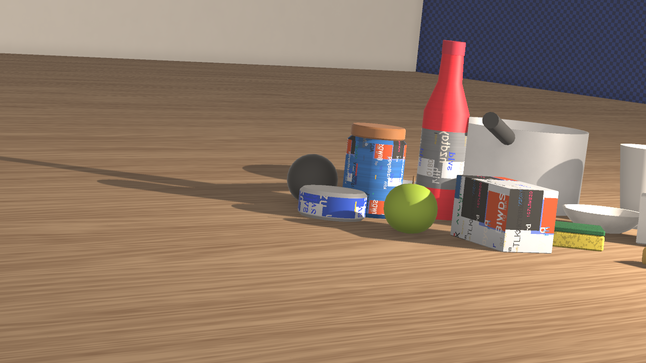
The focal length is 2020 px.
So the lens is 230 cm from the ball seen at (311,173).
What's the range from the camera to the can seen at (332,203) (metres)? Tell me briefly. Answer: The camera is 2.2 m from the can seen at (332,203).
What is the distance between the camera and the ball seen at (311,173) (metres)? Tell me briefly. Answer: Depth: 2.3 m.
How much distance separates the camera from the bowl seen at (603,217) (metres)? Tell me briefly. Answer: That's 2.33 m.
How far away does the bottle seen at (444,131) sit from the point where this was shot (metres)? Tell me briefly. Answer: The depth is 2.31 m.
